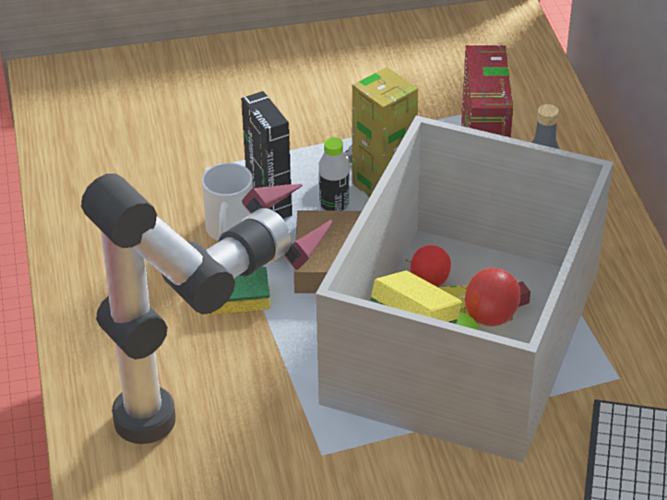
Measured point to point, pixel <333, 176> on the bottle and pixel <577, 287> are 0.4 m apart.
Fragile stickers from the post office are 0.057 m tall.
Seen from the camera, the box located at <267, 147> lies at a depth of 2.5 m.
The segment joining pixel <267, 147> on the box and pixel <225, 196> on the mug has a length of 0.1 m.
